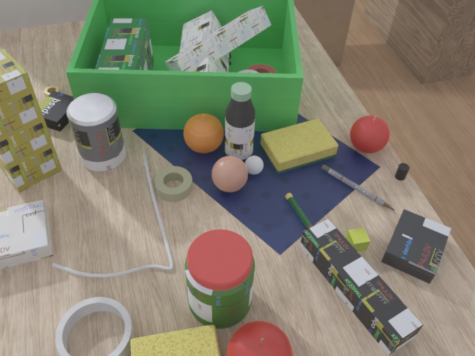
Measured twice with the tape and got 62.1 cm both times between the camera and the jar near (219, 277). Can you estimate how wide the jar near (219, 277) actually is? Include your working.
Depth = 62.1 cm, as given
Edges: (186, 278), (253, 278)
Apparent size = 253 - 186 = 67 px
Focal length ≈ 500 px
Physical size = depth · apparent size / focal length = 62.1 · 67 / 500 = 8.3 cm
